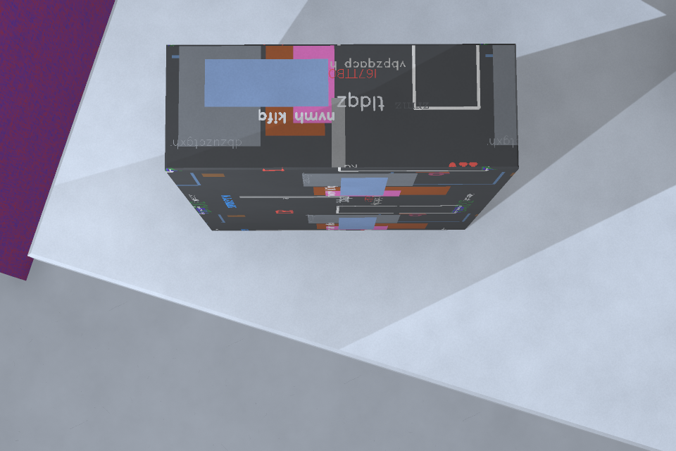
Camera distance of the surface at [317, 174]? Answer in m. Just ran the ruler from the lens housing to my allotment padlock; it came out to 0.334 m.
The surface at [317, 174] has a depth from the camera of 0.536 m.
